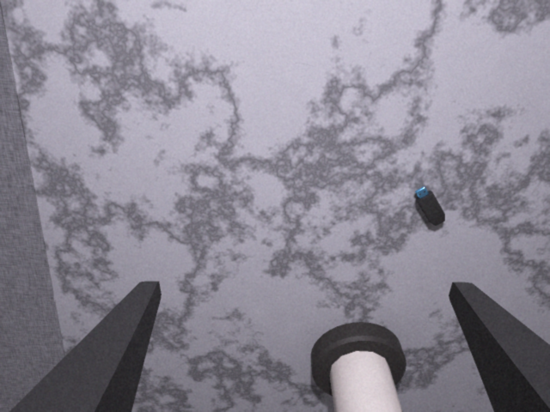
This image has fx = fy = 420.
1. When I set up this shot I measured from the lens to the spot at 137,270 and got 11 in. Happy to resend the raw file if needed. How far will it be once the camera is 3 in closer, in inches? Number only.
8
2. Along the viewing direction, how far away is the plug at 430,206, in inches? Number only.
9.9
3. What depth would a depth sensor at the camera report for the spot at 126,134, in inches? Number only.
9.2
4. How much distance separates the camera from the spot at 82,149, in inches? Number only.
9.3
